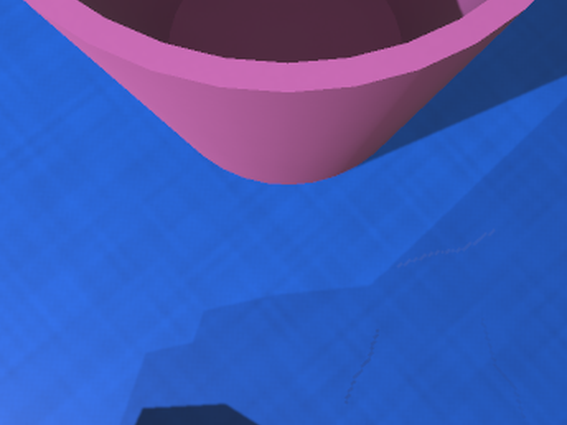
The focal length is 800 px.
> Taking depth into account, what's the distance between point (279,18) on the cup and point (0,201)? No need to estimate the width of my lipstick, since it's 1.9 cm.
6.4 cm
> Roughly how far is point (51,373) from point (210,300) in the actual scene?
3.1 cm
